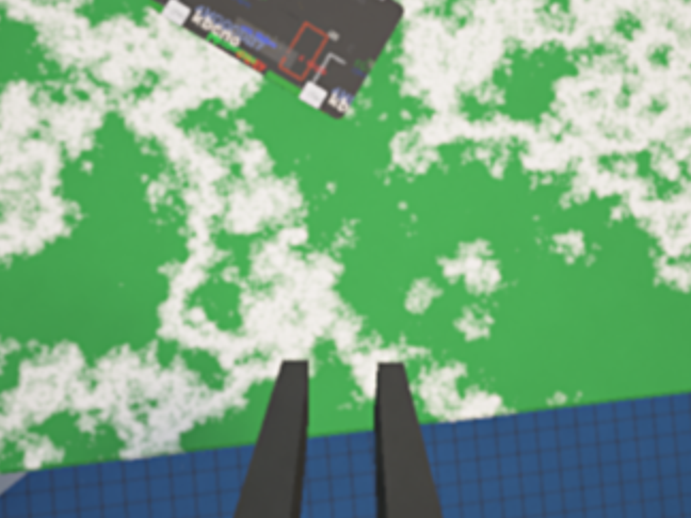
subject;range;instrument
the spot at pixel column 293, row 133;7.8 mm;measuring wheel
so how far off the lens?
It looks closer to 219 mm, so I'd double-check that 7.8 mm.

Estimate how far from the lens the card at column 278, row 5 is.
218 mm

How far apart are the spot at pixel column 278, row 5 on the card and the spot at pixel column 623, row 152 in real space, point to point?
153 mm

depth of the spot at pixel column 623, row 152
232 mm

